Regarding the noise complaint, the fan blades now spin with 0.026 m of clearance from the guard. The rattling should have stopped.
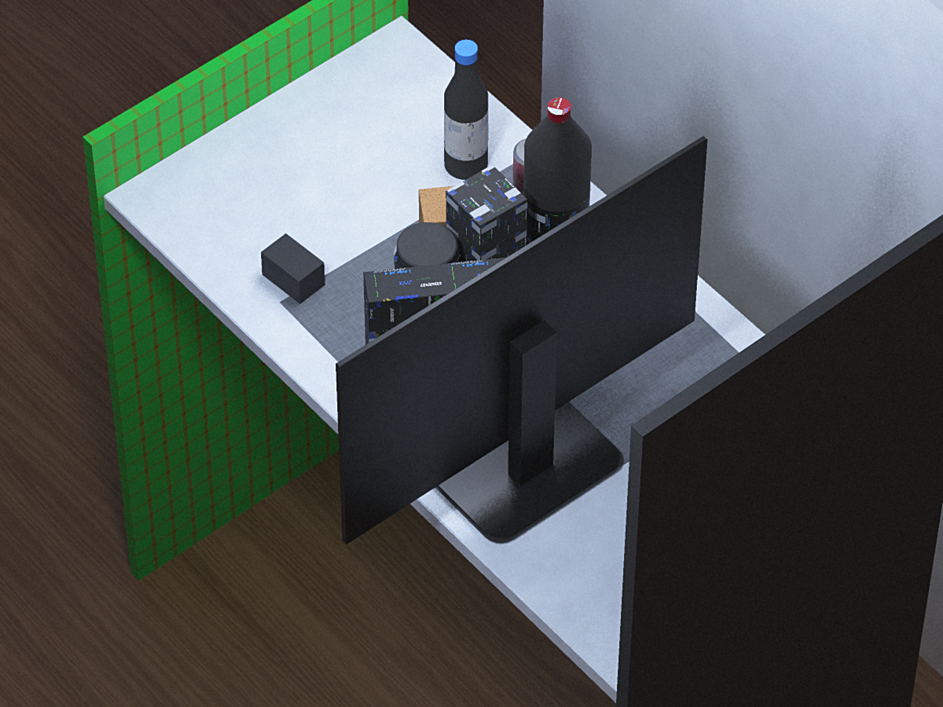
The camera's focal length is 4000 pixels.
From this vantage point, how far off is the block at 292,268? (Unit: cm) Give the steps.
Real span ≈ 8.9 cm
Edge pixels: (266, 247), (319, 288)
Apparent span = √((319 − 266)² + (288 − 247)²) = 67 px
Depth = focal length × real span / apparent span = 4000 × 8.9 / 67 = 531.3 cm
